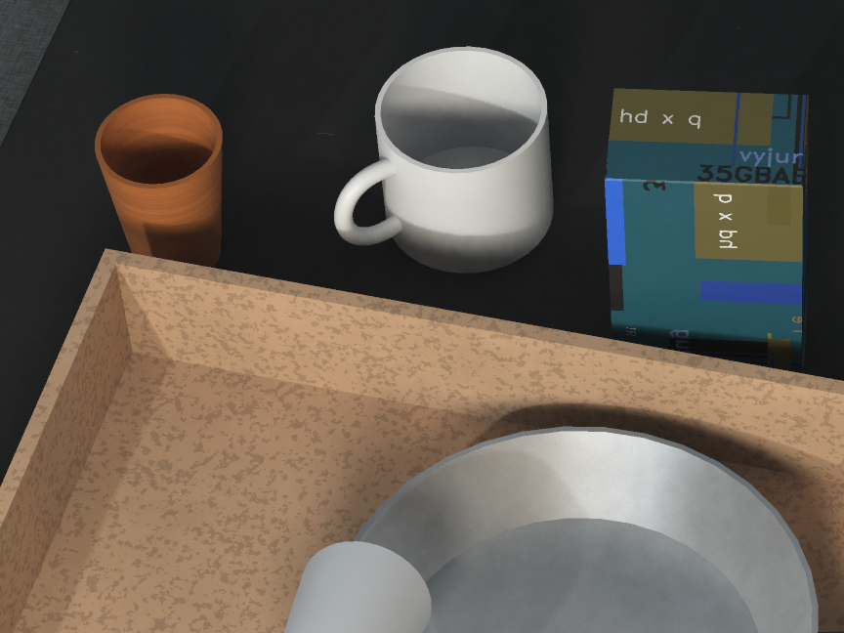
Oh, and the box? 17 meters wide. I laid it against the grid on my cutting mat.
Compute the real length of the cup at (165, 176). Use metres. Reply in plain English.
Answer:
Roughly 0.09 meters.
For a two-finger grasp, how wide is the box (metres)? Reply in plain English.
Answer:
I think there's been a mix-up: it looks like 0.1 meters, not 17 meters.
